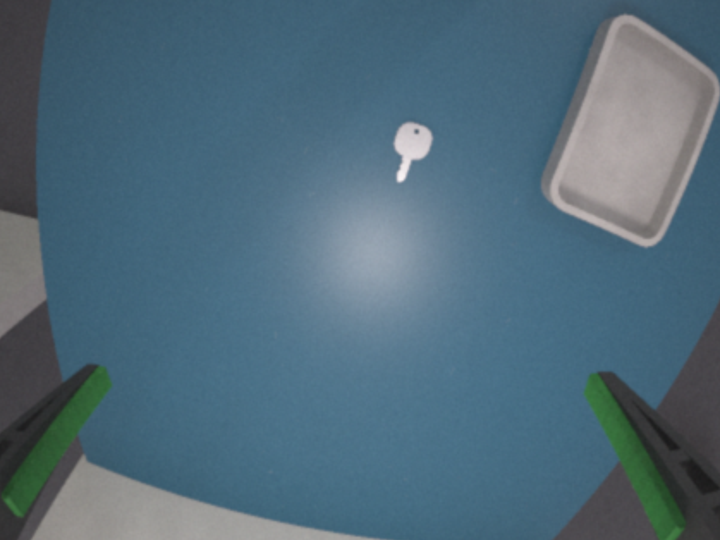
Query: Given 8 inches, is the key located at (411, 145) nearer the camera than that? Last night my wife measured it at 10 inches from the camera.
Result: no
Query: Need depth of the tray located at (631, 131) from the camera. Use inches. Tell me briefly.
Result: The distance from the camera to the tray located at (631, 131) is 9 inches.
